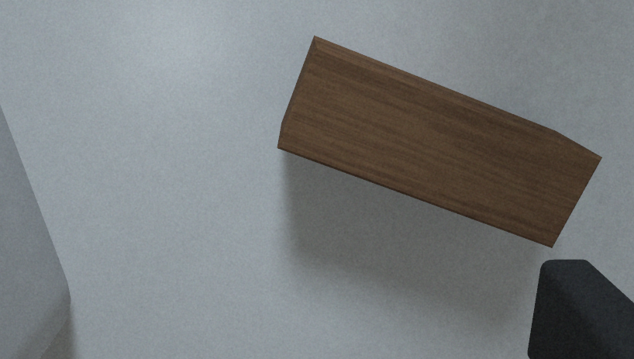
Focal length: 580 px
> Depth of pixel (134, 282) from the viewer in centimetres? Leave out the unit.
27.3
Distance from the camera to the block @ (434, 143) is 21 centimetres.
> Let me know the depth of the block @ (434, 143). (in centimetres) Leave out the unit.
21
